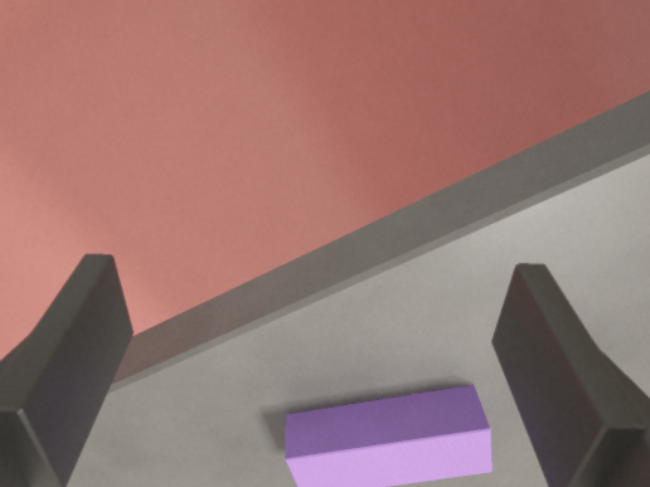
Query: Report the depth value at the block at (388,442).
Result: 7.3 inches
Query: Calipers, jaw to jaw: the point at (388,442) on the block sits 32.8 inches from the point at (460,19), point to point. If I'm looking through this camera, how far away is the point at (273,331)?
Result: 7.4 inches
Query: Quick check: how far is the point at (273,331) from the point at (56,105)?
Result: 35.9 inches
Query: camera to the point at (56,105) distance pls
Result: 35.2 inches
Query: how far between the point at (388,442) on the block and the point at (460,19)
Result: 32.8 inches
